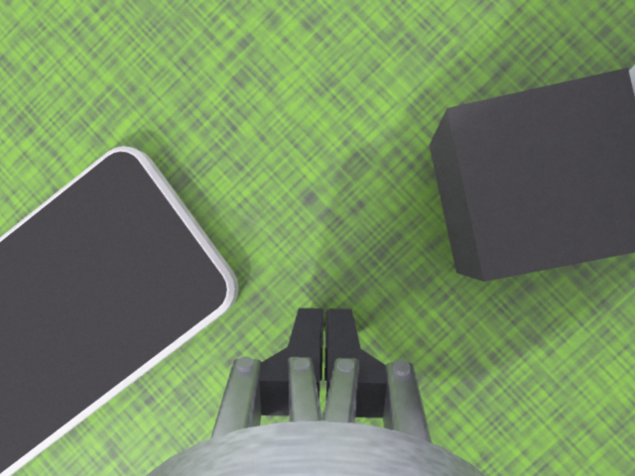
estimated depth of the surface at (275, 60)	17.3 cm
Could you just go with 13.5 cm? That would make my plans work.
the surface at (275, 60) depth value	17.3 cm
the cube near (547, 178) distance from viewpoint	11.8 cm
